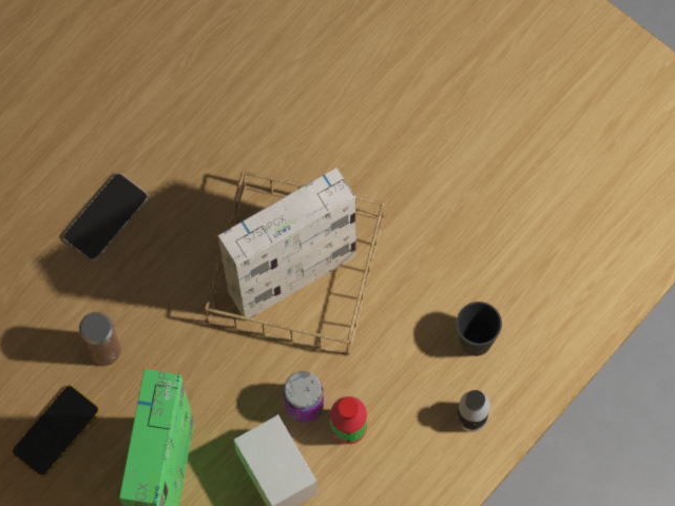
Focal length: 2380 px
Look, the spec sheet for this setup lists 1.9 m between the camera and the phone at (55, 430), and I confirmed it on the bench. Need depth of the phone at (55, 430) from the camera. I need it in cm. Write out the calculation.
Distance from the camera = 190.0 cm (as stated)
So the depth is 190.0 cm.
